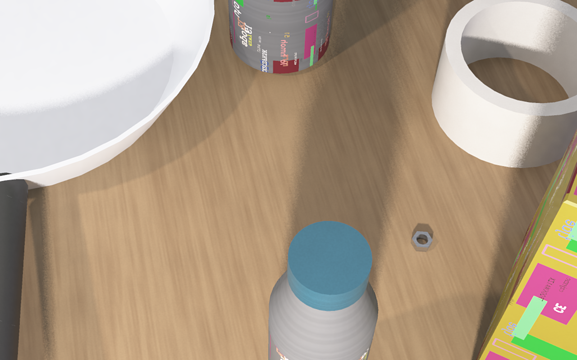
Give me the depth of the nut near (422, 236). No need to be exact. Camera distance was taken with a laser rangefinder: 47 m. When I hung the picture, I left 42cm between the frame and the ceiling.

I think there's been a mix-up: it looks like 47cm, not 47 m.

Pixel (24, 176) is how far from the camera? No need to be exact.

Roughly 43cm

